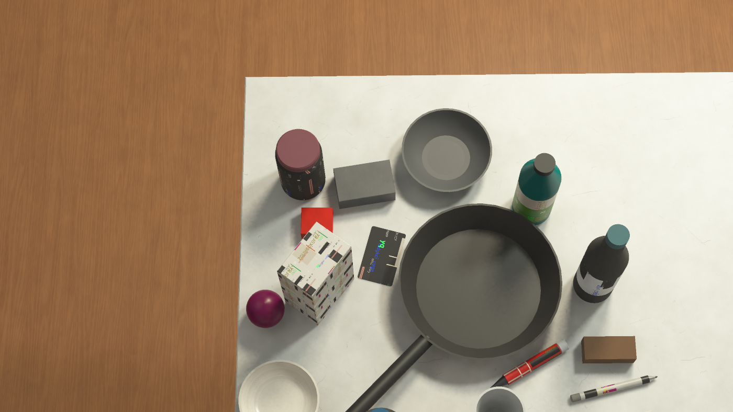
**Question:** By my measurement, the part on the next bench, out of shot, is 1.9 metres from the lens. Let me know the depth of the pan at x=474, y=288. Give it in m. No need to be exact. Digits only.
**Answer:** 2

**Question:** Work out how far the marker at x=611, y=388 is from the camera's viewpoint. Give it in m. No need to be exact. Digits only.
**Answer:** 1.9

